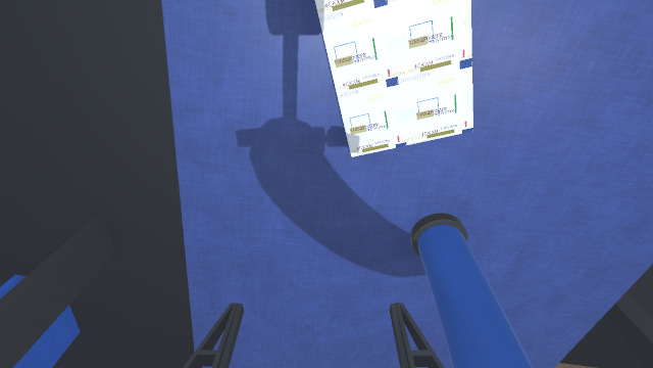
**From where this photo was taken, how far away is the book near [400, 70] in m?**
0.365 metres from the camera.

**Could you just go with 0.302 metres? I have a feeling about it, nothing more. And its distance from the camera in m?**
Maybe 0.365 metres.

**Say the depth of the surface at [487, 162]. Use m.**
It's about 0.454 metres away.

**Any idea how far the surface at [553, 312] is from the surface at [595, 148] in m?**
Just about 0.357 metres.

